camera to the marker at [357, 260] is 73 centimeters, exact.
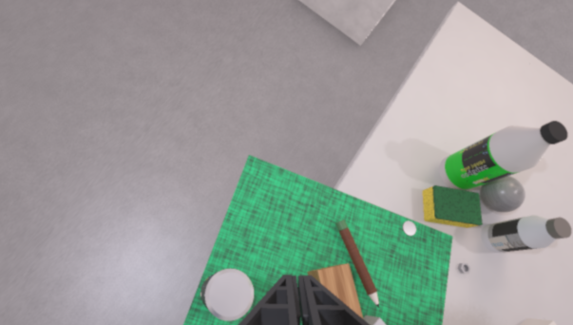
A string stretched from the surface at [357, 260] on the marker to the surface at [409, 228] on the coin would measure 16 centimeters.
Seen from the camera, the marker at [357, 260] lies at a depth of 73 centimeters.
